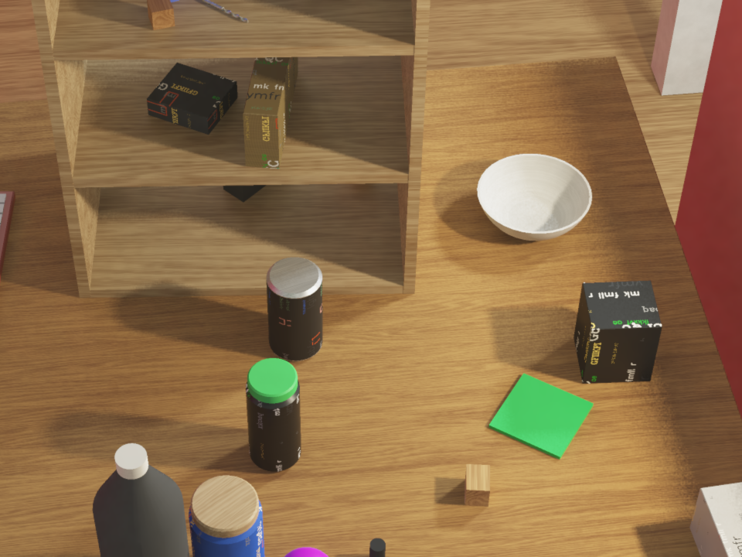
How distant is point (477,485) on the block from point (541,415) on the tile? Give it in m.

~0.15 meters

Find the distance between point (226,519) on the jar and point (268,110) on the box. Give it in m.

~0.49 meters

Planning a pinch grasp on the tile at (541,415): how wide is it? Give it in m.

~0.09 meters

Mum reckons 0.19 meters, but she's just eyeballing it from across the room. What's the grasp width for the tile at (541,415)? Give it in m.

~0.09 meters

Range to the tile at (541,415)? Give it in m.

~1.99 meters

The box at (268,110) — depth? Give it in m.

~1.93 meters

